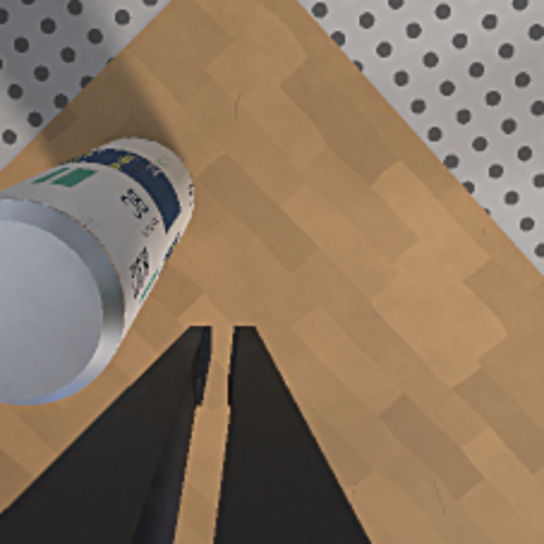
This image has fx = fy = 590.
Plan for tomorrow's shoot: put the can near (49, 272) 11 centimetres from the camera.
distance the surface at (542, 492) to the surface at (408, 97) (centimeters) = 21.2
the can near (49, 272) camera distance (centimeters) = 13.7
